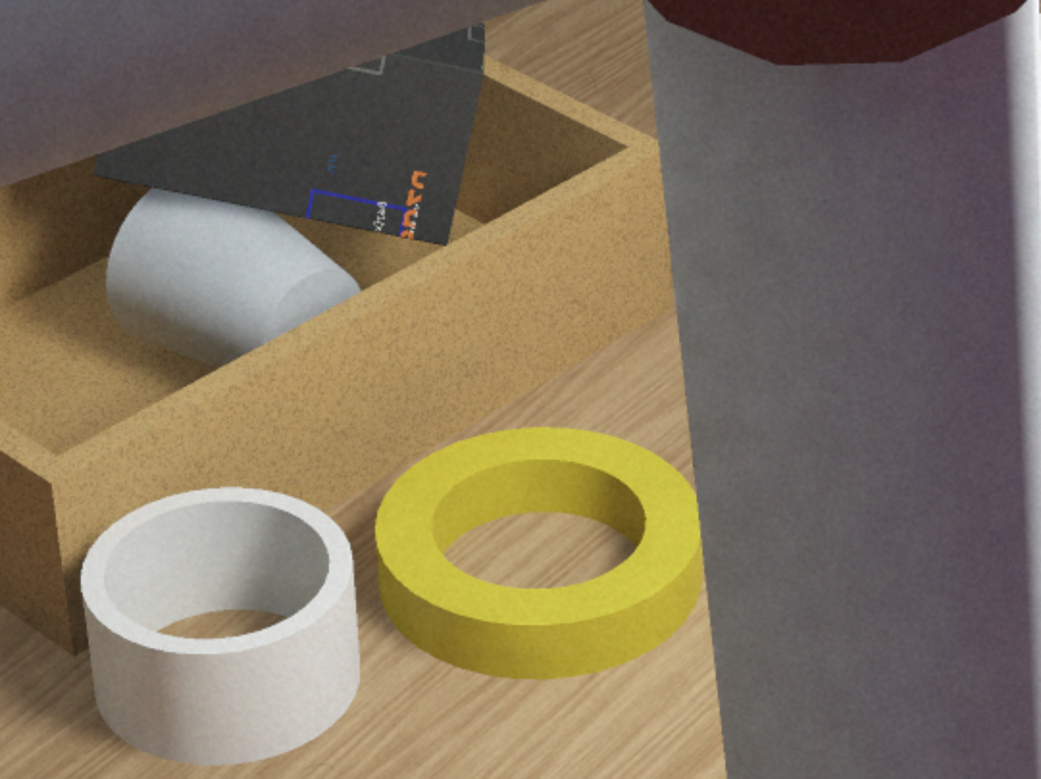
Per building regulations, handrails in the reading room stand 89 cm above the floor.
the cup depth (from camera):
133 cm
